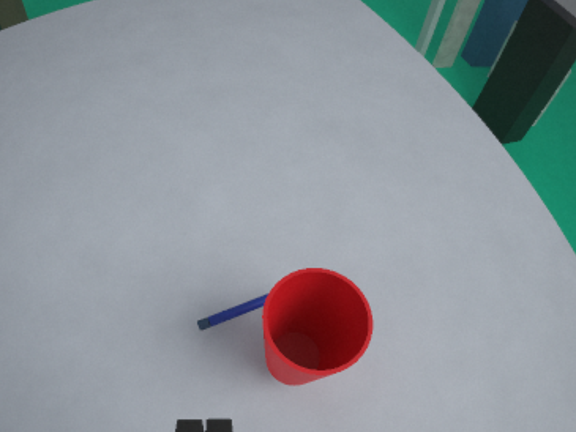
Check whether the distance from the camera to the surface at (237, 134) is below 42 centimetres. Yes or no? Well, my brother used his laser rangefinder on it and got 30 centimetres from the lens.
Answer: Yes.
